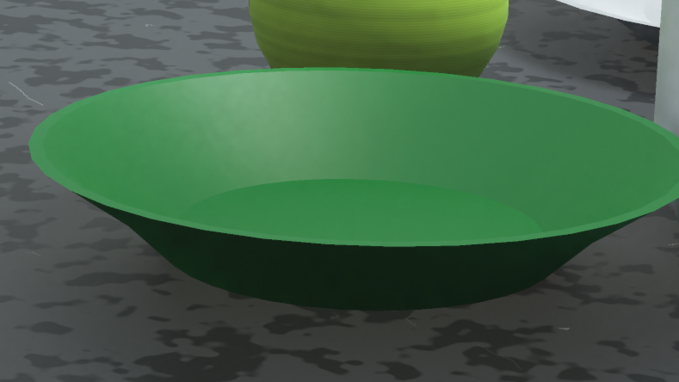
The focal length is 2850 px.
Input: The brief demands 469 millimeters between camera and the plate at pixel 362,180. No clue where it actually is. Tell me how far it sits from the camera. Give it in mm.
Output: Roughly 648 millimeters from the viewpoint.
